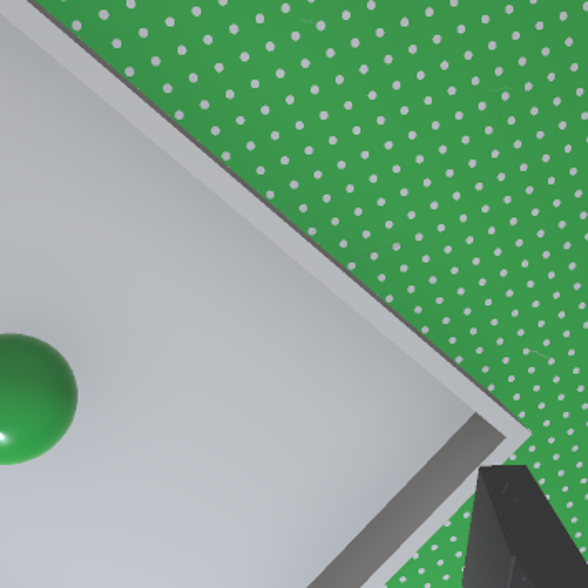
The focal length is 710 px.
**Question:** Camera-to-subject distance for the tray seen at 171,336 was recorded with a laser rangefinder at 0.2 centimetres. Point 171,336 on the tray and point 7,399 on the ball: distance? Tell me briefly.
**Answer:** Looks like 6.4 centimetres.

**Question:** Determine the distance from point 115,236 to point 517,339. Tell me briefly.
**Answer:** 16.3 centimetres or so.

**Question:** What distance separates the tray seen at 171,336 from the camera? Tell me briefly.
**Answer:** I think there's been a mix-up: it looks like 26 centimetres, not 0.2 centimetres.

